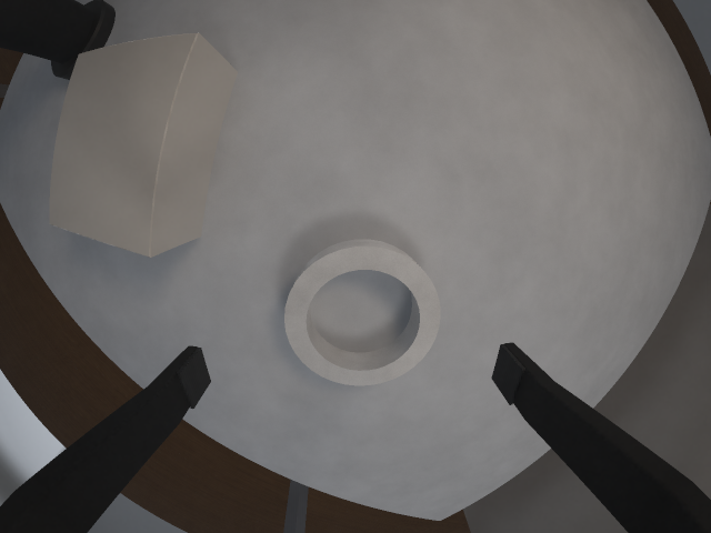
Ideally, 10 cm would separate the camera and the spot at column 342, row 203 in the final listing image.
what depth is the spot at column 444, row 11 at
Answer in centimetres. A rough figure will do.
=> 14
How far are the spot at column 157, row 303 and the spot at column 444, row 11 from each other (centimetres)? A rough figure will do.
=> 33
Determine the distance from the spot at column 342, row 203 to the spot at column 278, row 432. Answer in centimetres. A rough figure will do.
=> 23
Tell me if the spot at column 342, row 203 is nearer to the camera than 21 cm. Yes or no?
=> Yes
